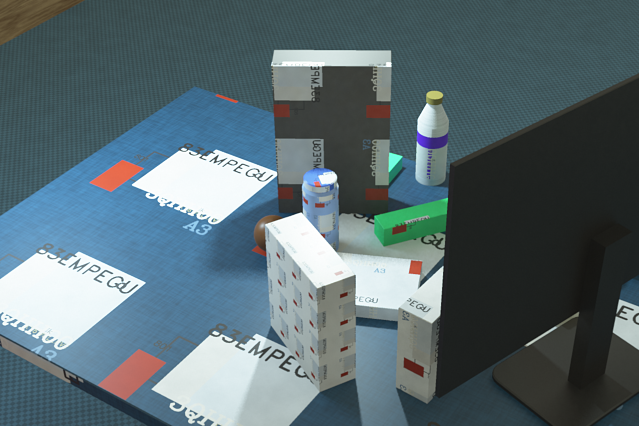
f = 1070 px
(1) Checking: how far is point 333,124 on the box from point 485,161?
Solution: 0.67 metres.
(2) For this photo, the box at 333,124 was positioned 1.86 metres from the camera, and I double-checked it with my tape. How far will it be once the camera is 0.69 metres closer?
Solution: 1.17 metres.
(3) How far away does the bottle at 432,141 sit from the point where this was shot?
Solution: 1.98 metres.
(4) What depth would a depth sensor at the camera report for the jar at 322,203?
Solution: 1.8 metres.
